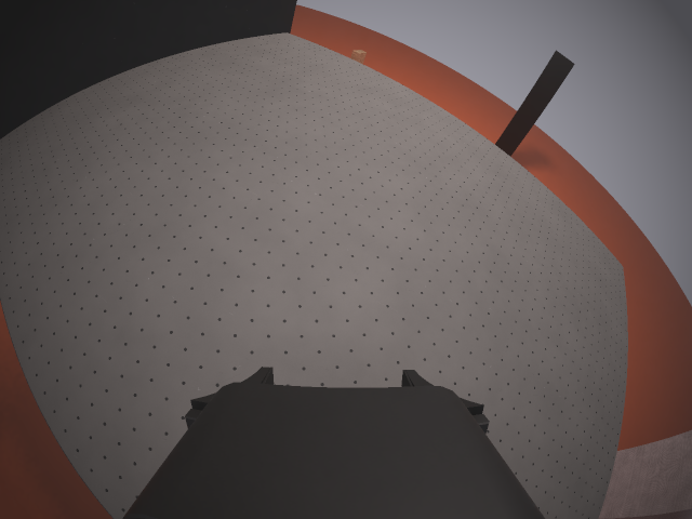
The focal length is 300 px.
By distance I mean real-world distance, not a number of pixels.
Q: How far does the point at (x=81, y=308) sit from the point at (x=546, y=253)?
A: 49.9 cm
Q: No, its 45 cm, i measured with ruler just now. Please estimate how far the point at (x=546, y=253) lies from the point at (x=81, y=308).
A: 45 cm
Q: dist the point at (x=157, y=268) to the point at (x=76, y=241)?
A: 8.4 cm
